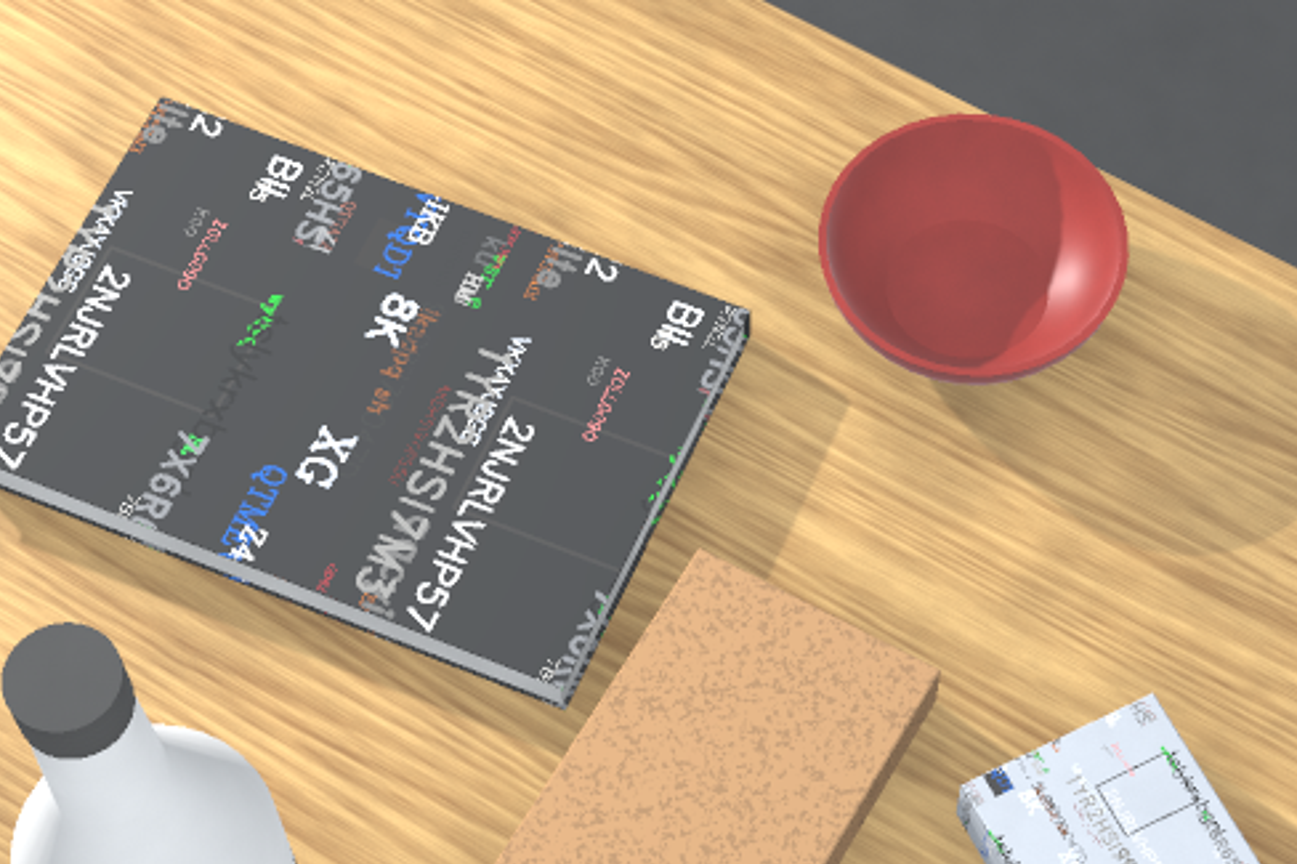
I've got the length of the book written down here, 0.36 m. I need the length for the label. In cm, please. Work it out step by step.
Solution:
True size = 36.0 cm (from the question)
There's nothing to calculate: the length is 36.0 cm.
